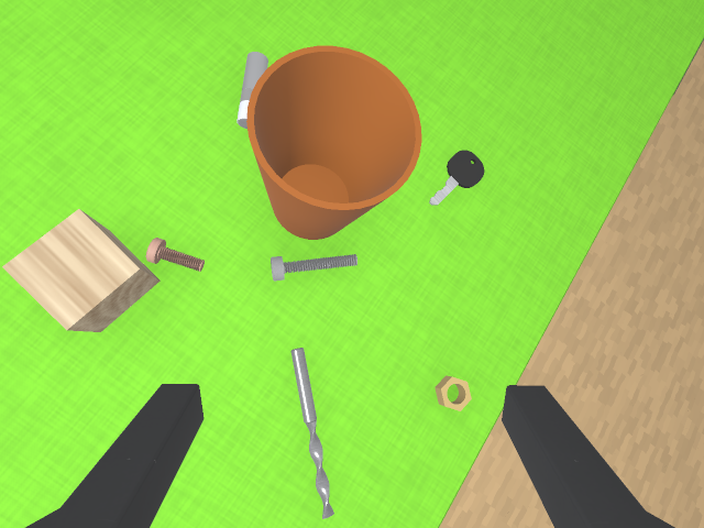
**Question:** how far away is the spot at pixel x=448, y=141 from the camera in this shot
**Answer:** The depth is 313 mm.

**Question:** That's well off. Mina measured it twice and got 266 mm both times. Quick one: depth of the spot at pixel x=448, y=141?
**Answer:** Depth: 266 mm.

